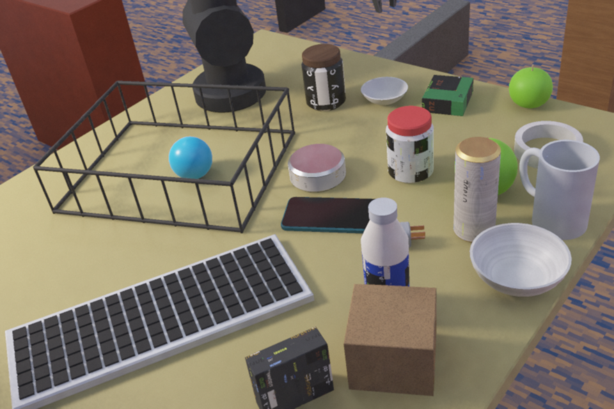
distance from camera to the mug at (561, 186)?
0.835 metres

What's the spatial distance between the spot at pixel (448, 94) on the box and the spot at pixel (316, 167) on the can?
0.287 metres

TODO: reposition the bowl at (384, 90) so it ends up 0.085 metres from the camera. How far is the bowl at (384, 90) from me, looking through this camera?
1.225 metres

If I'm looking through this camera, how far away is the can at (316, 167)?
1.009 metres

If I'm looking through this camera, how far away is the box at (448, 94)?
1.144 metres

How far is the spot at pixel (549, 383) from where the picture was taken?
1.666 metres

